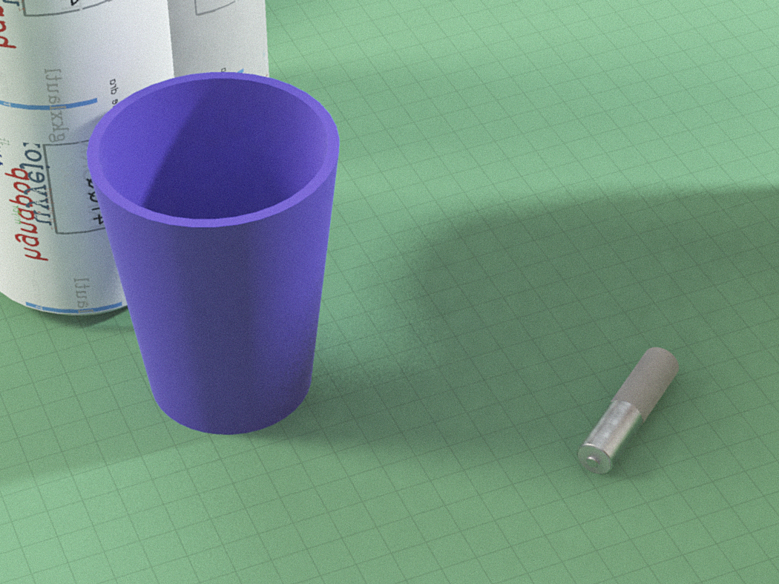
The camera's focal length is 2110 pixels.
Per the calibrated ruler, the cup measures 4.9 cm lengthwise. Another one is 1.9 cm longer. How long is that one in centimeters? 6.8 cm
